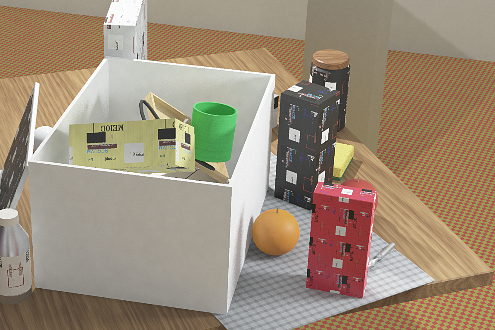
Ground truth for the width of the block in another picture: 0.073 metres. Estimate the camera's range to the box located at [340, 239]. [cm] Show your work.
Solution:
Physical size ≈ 9.3 cm
Edges: (309, 236), (371, 243)
Size in pixels = √((371 - 309)² + (243 - 236)²) = 62 px
Focal length ≈ 1130 px
Distance = focal length × physical size / size in pixels = 1130 × 9.3 / 62 = 169.5 cm
